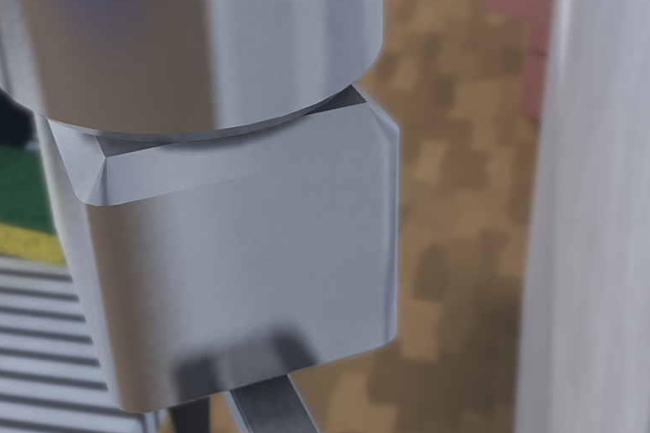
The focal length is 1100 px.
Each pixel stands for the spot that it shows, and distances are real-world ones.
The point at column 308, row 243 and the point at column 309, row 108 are 2.1cm apart.
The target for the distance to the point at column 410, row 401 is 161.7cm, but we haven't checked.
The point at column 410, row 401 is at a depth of 166.9cm.
